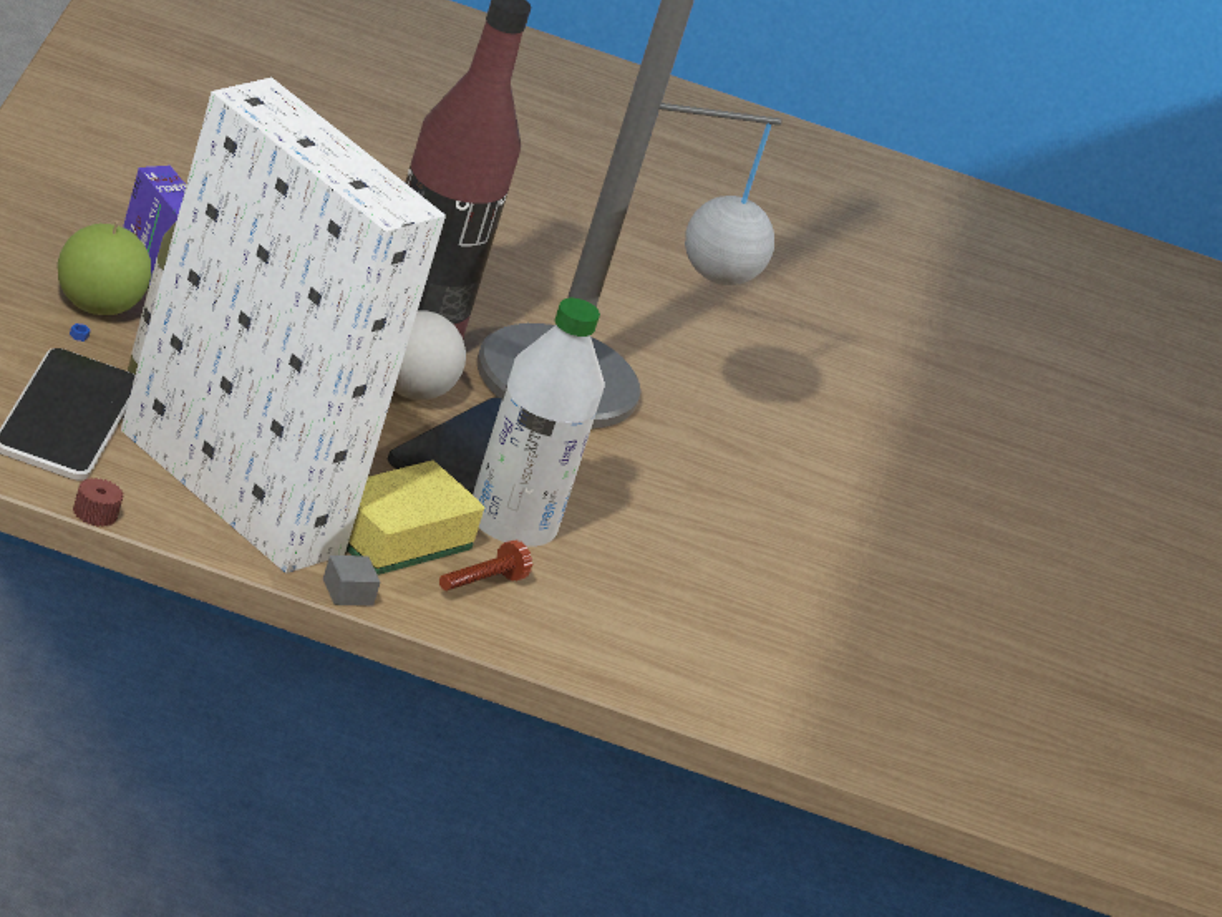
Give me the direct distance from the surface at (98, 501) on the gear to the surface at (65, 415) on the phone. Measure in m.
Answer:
approximately 0.12 m
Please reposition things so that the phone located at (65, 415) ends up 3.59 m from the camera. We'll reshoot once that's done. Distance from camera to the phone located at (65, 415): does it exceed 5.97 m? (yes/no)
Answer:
no
